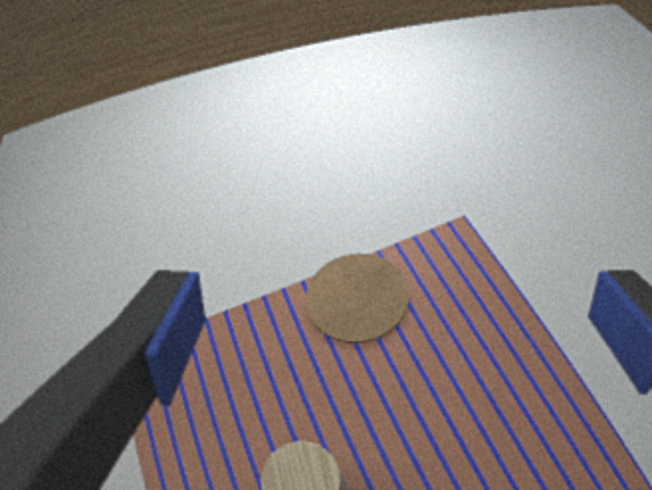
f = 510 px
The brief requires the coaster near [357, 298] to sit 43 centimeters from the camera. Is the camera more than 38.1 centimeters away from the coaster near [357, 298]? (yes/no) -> yes
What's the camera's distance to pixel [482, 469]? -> ~36.3 centimeters
